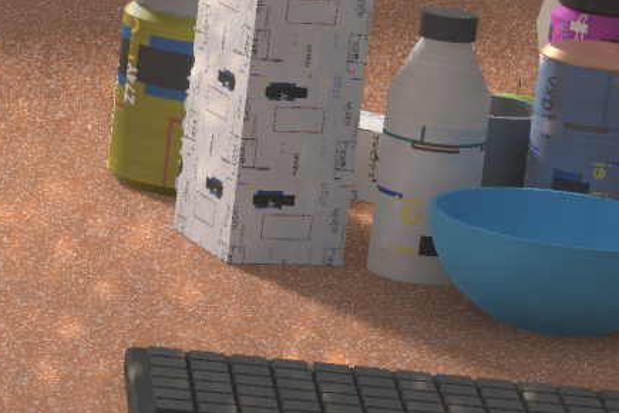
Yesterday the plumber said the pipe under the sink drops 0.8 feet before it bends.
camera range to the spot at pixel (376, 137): 8.3 feet
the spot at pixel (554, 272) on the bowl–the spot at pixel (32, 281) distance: 0.8 feet
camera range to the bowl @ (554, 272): 7.4 feet
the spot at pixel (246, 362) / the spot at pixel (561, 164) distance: 1.2 feet
